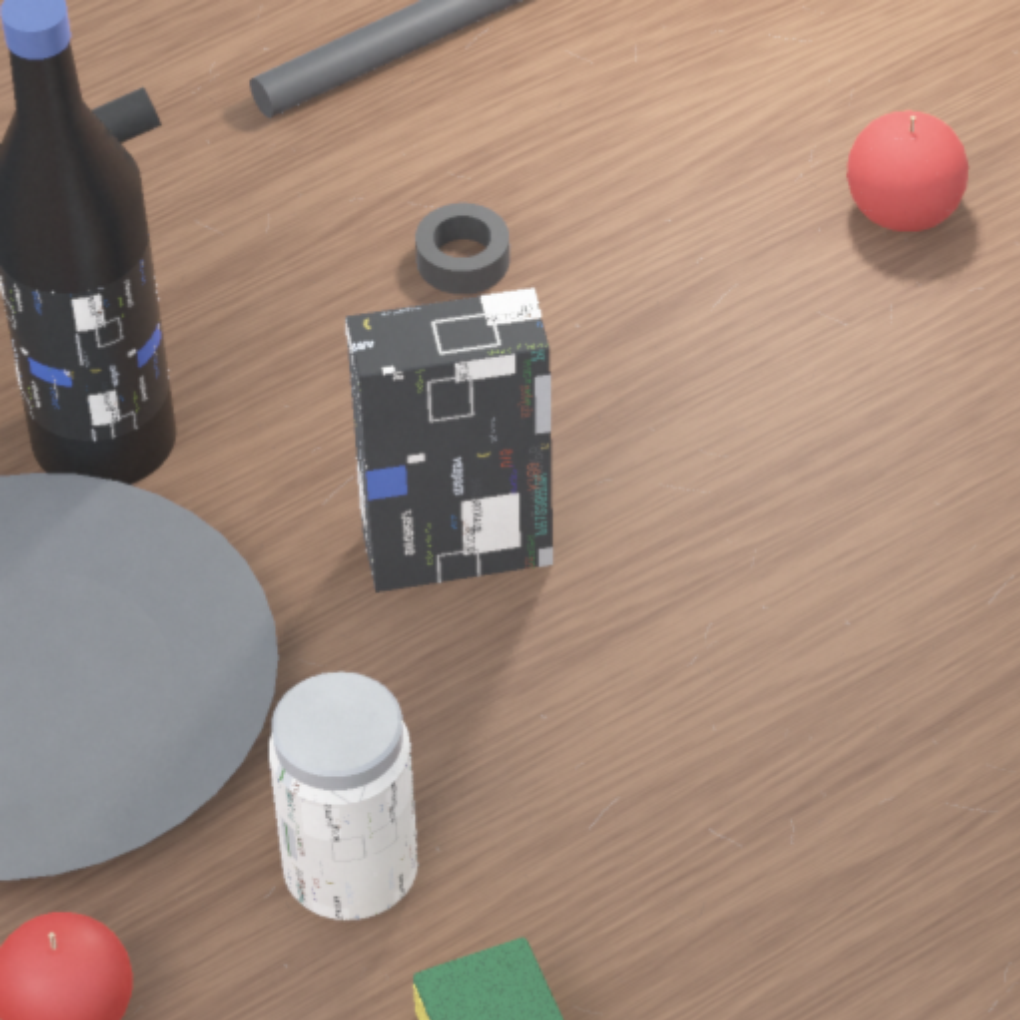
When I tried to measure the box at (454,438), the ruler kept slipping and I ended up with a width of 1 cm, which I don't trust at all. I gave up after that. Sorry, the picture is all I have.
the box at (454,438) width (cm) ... 10
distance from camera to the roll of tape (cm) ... 195
